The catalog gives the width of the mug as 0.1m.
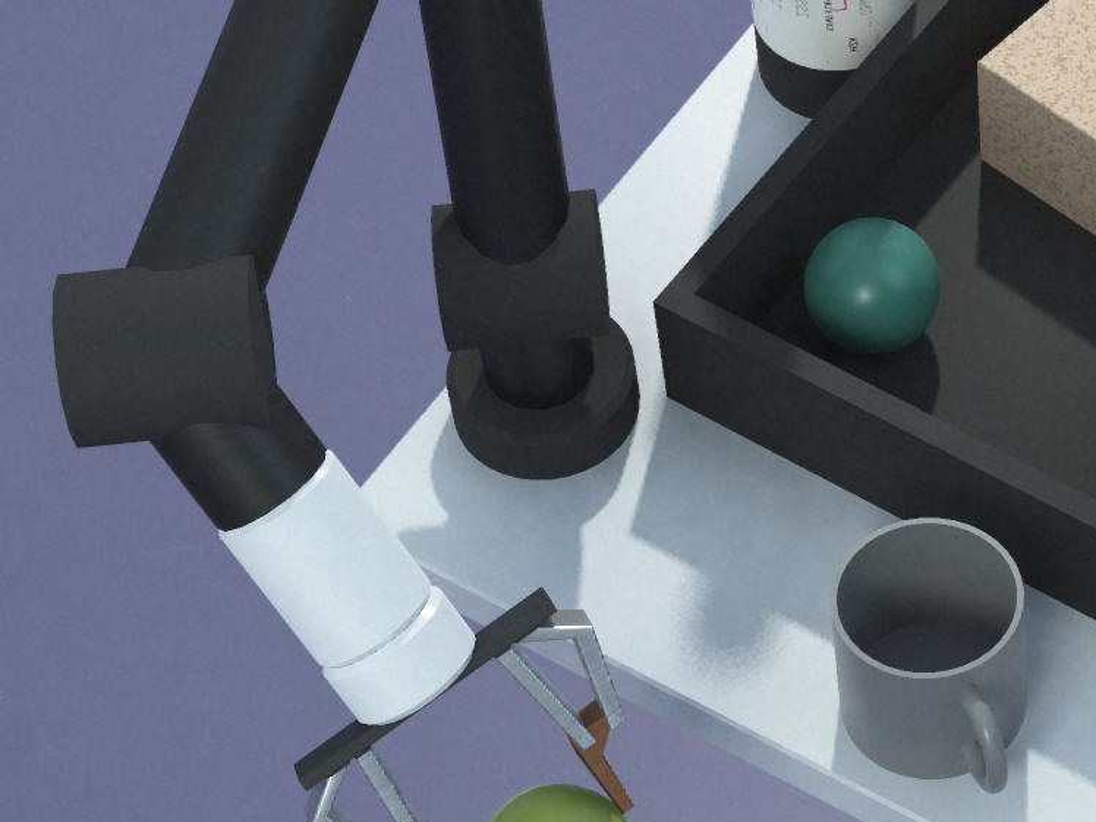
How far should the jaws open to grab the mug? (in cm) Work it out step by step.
Actual size ≈ 10.0 cm (as stated)
There's nothing to calculate: the width is 10.0 cm.
